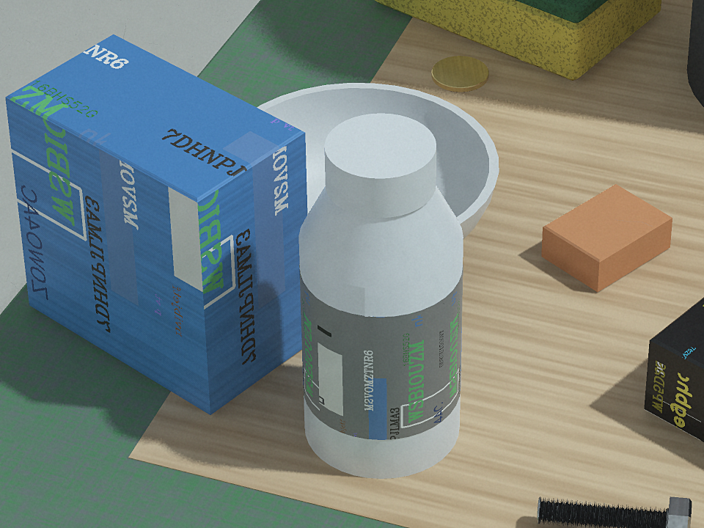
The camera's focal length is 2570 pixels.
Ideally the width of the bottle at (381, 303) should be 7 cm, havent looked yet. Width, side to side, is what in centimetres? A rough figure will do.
4

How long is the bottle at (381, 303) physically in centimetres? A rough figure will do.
11

